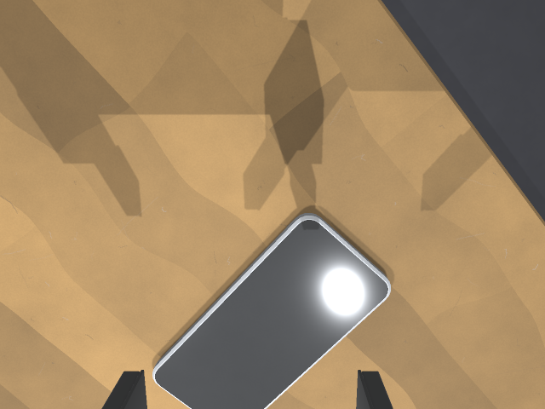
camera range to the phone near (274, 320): 23 centimetres.
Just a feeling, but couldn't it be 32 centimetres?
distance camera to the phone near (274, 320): 23 centimetres.
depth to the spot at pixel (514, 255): 23 centimetres.
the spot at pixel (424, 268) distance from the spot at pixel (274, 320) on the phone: 9 centimetres.
